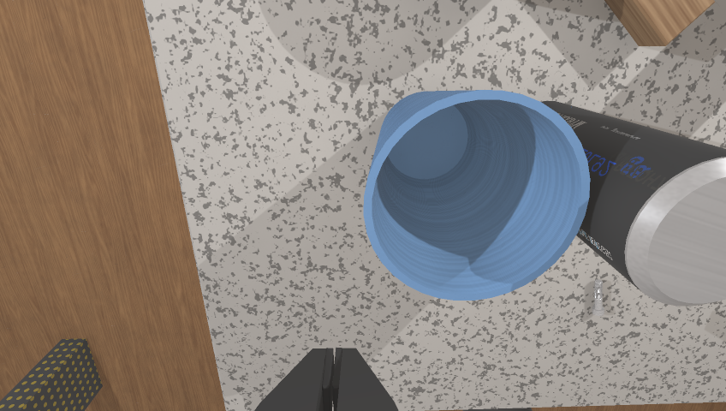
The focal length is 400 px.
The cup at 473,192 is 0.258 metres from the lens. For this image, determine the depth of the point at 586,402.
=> 0.397 metres.
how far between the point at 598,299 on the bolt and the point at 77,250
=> 1.544 metres.
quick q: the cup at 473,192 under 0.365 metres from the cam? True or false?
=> True.
